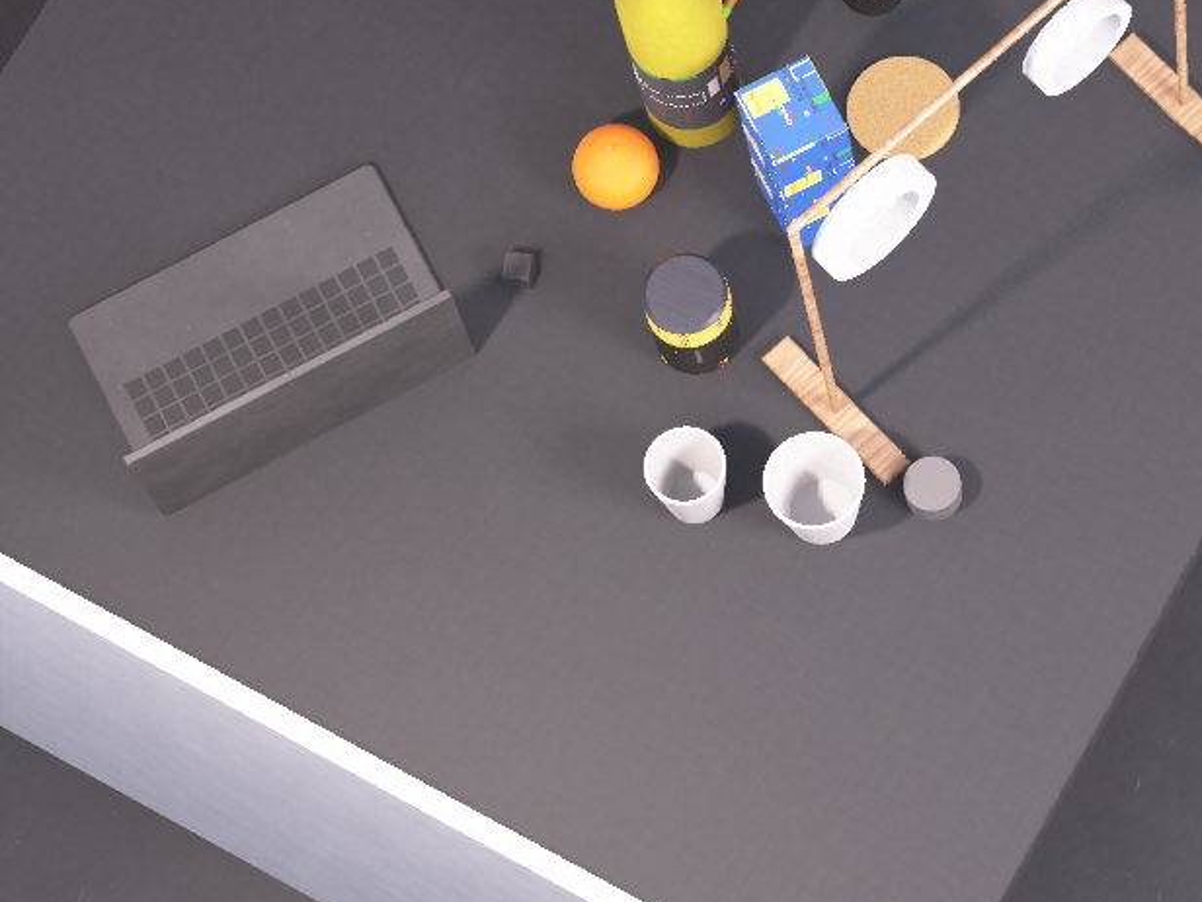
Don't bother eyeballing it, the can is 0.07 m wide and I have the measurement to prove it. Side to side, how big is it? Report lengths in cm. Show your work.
Physical span = 7.0 cm, as given
There's nothing to calculate: the width is 7.0 cm.
